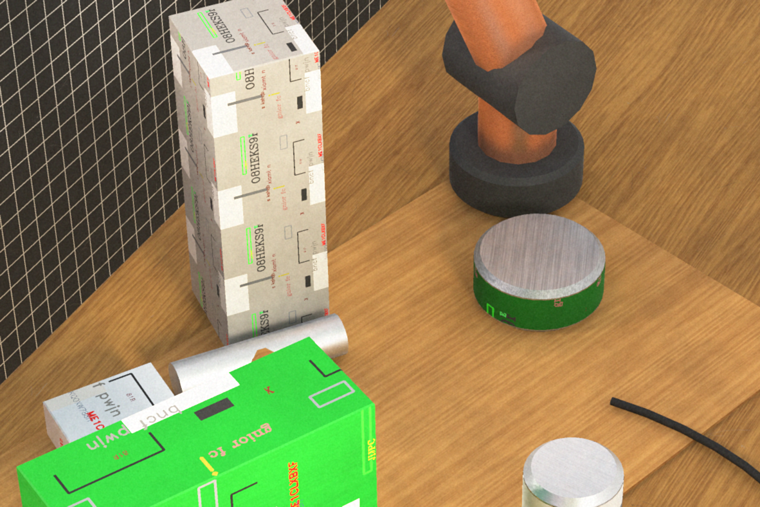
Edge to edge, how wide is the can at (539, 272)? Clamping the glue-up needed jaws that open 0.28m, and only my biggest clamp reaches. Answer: Approx. 0.08m
